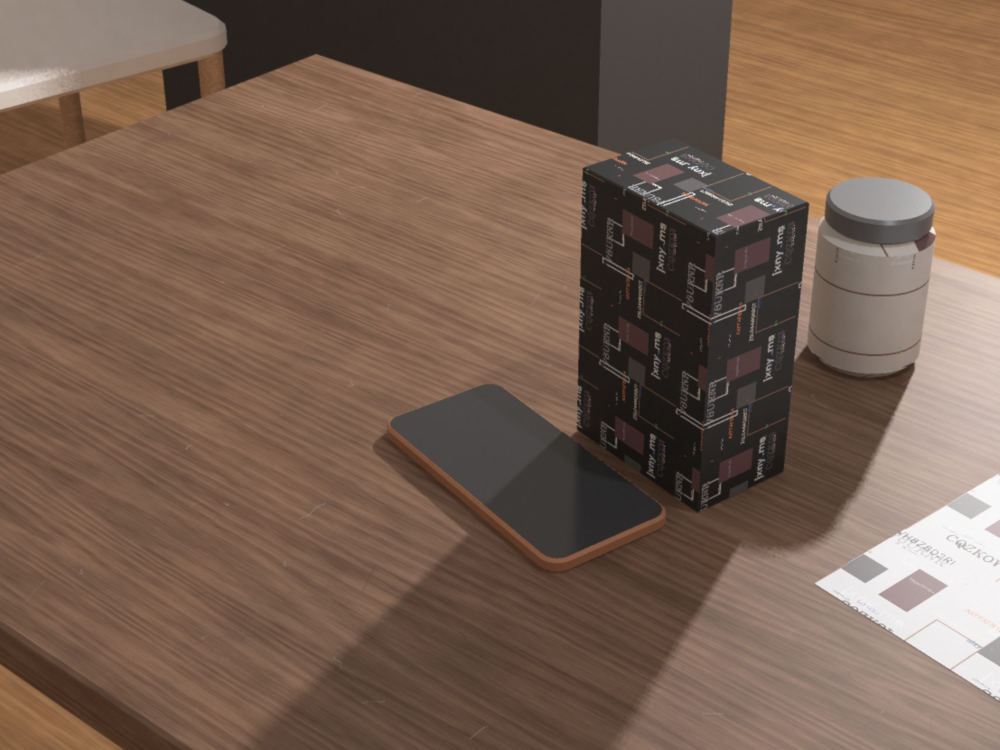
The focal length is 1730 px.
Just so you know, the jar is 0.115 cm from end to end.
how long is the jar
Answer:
I think there's been a mix-up: it looks like 0.115 meters, not 0.115 cm.
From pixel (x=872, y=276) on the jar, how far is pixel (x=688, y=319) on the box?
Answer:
0.17 meters
